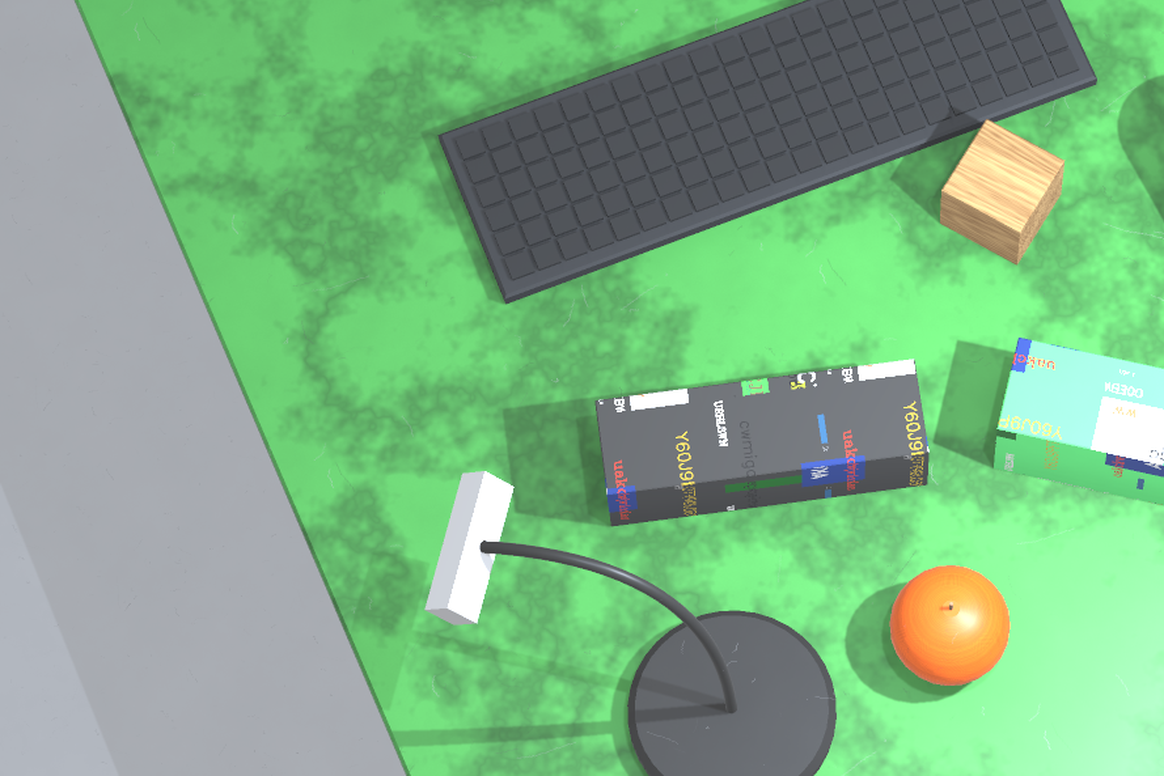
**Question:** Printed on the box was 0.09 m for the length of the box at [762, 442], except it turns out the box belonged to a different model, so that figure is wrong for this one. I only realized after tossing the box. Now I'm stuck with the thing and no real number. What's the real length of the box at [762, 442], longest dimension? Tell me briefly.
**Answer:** I'd put the box at [762, 442] at 0.21 m.

